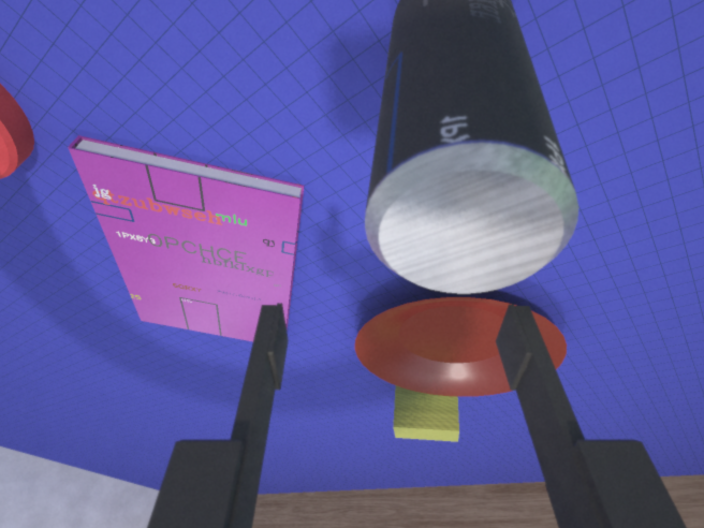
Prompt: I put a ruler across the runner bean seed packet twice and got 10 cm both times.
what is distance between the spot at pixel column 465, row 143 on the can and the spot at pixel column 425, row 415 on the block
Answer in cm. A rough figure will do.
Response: 42

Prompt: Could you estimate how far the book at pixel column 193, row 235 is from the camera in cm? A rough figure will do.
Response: 31

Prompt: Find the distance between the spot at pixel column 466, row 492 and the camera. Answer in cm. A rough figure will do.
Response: 82

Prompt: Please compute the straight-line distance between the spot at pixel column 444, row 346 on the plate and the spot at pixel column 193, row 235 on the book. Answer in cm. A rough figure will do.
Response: 25

